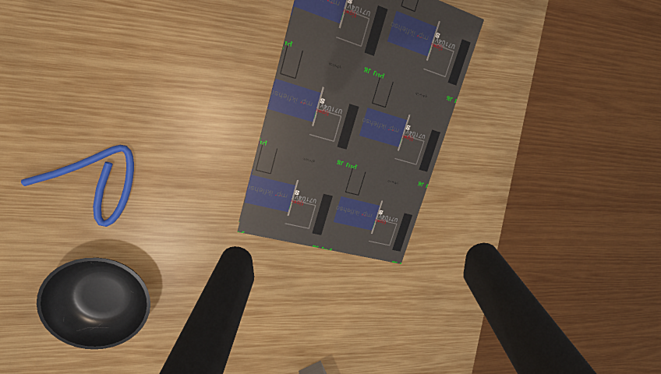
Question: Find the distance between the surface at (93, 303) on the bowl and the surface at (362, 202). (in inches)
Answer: It's about 10.4 inches.

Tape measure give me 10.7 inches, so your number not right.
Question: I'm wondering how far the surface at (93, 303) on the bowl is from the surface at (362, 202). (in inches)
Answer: Straight line: 10.7 inches.

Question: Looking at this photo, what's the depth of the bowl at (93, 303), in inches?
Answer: The depth is 13 inches.

